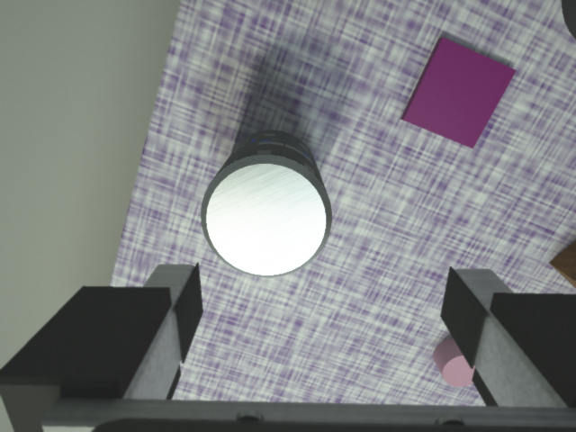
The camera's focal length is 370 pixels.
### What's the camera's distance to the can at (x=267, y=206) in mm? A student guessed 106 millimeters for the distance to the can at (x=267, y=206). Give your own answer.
Around 200 millimeters

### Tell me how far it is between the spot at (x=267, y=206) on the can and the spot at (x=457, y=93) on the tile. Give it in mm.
Around 181 millimeters

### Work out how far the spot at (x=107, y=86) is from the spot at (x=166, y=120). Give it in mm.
Around 854 millimeters

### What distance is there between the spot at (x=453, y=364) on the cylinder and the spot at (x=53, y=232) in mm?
Around 1195 millimeters

